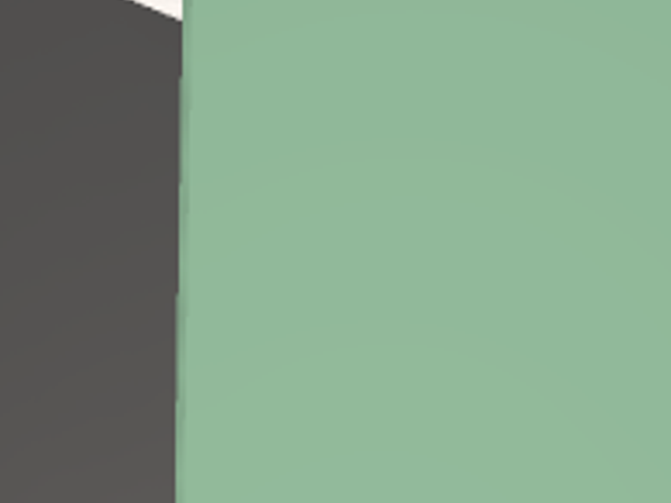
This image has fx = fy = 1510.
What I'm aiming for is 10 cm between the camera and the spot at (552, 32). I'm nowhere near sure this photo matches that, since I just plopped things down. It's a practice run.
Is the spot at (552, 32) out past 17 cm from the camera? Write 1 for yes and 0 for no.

1

